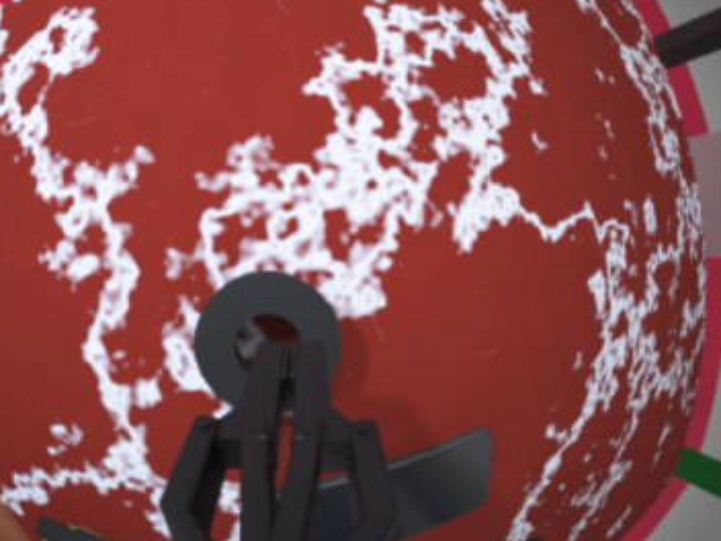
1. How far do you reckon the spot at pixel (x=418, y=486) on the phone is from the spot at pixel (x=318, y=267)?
159 millimetres
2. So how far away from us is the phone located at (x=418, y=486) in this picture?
198 millimetres
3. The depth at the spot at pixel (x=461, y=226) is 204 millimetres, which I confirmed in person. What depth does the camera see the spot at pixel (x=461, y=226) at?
204 millimetres
